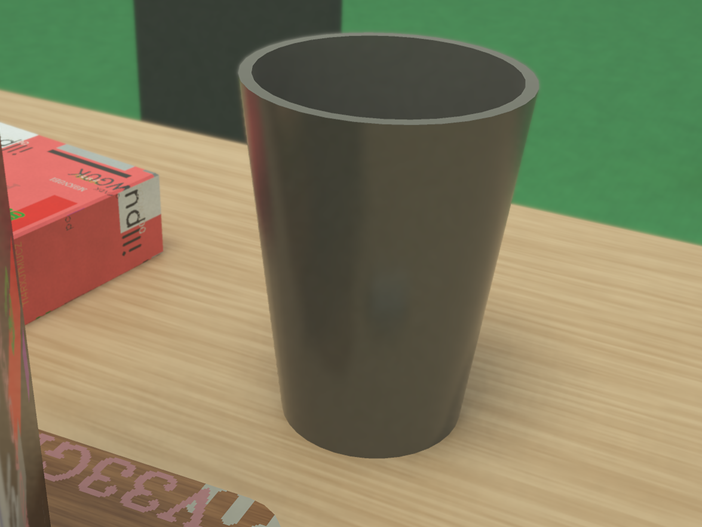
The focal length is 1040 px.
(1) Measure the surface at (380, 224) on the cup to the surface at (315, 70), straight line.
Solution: About 6cm
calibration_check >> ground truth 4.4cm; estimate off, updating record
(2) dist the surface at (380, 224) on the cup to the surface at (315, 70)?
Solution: 4.4cm
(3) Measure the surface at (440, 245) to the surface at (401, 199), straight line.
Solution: About 1.1cm
